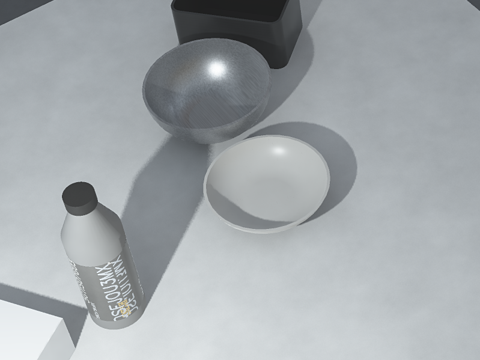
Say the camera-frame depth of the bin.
Roughly 1466 mm.
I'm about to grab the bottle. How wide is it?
Roughly 57 mm.
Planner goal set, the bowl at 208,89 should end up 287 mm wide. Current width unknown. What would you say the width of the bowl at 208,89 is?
Roughly 142 mm.
